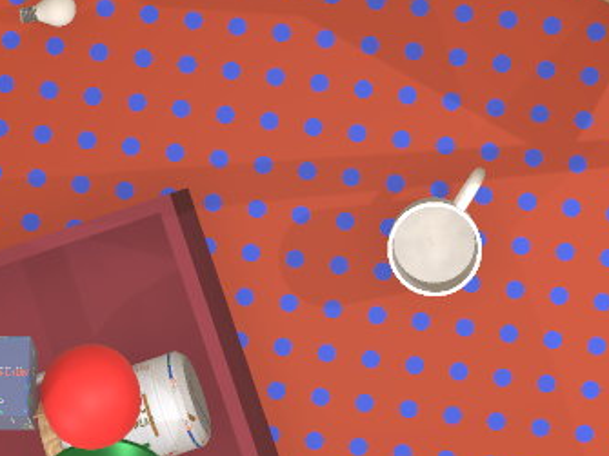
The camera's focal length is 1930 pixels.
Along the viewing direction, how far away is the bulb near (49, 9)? 5.3 feet
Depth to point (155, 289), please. 5.4 feet
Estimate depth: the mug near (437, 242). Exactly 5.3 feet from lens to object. 5.3 feet
